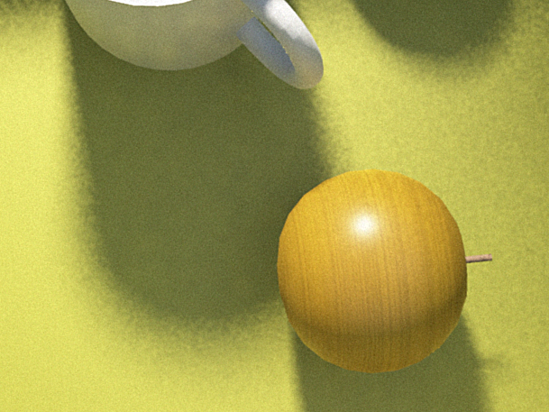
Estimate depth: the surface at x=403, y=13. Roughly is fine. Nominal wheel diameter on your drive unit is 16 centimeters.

The surface at x=403, y=13 has a depth from the camera of 44 centimeters.

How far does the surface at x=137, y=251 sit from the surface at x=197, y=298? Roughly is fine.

Measured in 3D, the distance from the surface at x=197, y=298 to the surface at x=137, y=251 is 3 centimeters.

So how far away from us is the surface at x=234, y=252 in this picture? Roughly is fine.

The surface at x=234, y=252 is at a depth of 43 centimeters.

